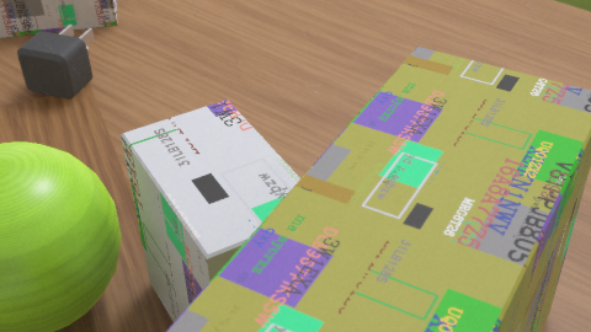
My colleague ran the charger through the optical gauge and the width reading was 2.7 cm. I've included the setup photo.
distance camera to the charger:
31.3 cm
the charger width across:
2.7 cm
